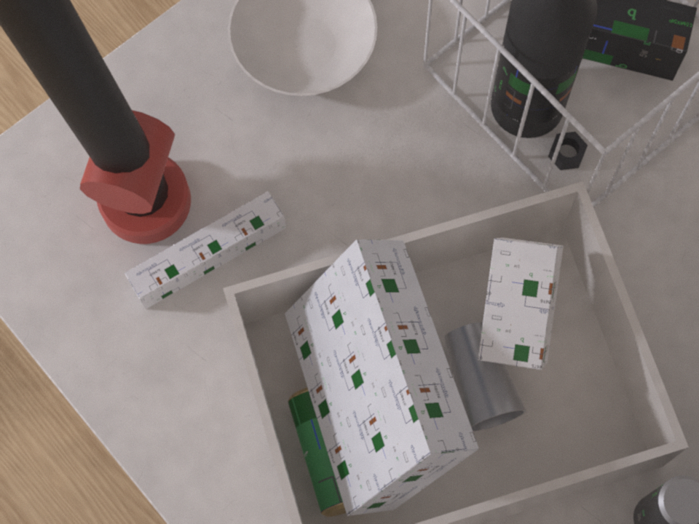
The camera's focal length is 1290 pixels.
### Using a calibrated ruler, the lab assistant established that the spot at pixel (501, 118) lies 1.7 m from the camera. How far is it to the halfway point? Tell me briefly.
Going by the figure you gave, it's 0.85 m.

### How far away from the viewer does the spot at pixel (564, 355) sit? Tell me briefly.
Measured from the camera, the spot at pixel (564, 355) is 1.62 m away.

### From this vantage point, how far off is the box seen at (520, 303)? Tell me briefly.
The depth of the box seen at (520, 303) is 1.46 m.

